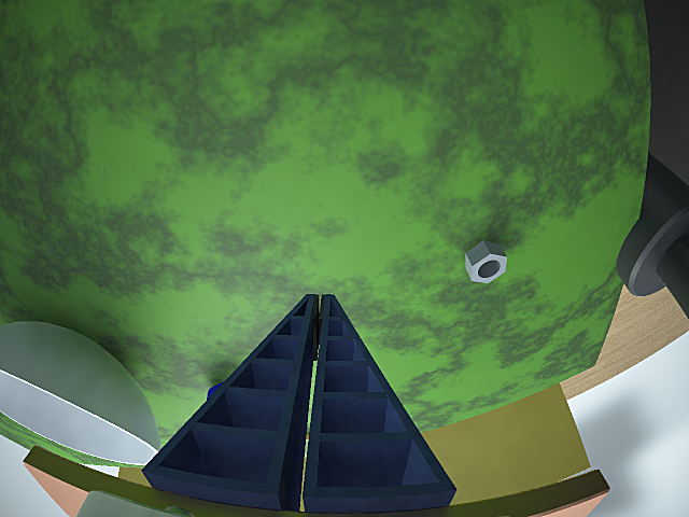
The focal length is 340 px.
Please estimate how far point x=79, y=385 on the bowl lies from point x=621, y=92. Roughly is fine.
My estimate is 31 cm.
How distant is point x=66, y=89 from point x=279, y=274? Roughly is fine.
Approximately 13 cm.
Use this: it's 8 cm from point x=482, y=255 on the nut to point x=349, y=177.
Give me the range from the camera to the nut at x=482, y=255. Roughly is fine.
16 cm from the camera.
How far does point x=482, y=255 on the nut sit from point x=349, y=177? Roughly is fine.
8 cm, going by the figure you gave.
